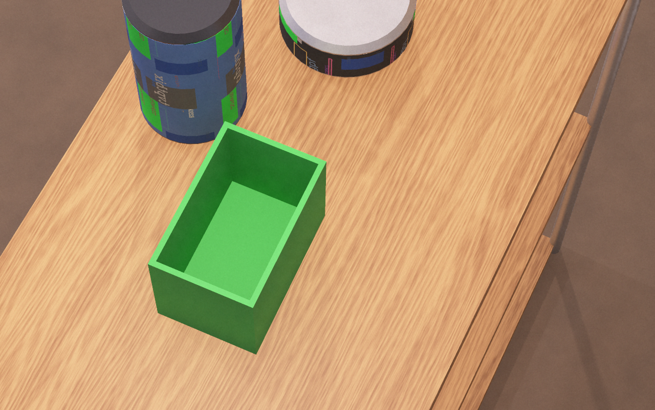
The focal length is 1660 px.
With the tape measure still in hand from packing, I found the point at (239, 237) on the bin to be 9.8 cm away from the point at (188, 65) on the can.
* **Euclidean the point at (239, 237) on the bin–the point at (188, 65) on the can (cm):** 9.8
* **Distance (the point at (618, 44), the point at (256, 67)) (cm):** 24
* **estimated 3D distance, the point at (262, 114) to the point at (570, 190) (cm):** 36.1
